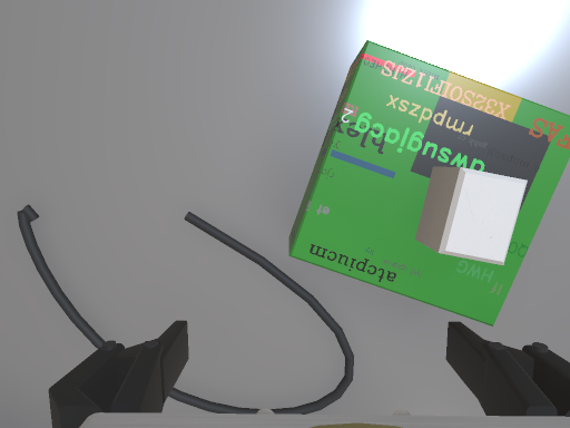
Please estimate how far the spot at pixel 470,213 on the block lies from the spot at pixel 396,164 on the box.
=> Taking depth into account, the spot at pixel 470,213 on the block and the spot at pixel 396,164 on the box are 3.3 cm apart.
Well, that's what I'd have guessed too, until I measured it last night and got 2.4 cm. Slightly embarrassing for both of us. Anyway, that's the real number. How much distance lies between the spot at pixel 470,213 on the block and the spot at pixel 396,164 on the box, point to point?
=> Measured point to point, the spot at pixel 470,213 on the block and the spot at pixel 396,164 on the box are 2.4 cm apart.
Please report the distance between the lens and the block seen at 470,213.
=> Measured from the camera, the block seen at 470,213 is 8.3 cm away.
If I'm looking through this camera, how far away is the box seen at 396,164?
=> The box seen at 396,164 is at a depth of 9.9 cm.
